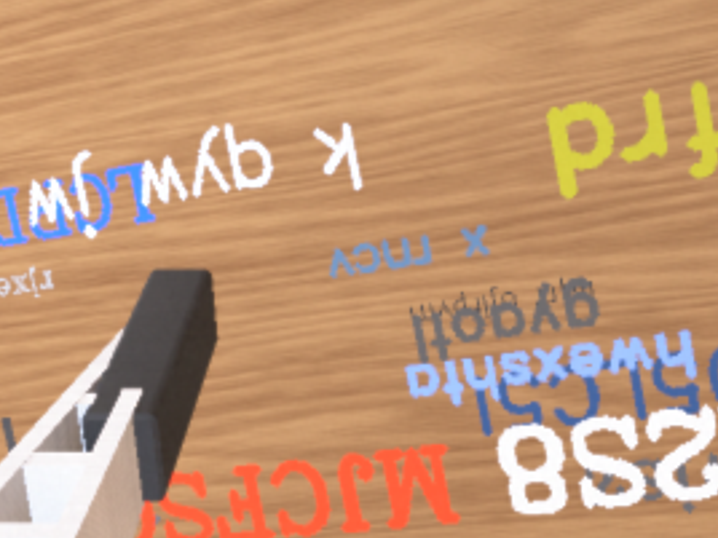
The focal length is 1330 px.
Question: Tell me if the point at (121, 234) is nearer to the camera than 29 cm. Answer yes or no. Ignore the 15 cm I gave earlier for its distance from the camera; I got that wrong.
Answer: no

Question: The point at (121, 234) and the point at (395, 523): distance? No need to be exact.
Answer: around 14 cm

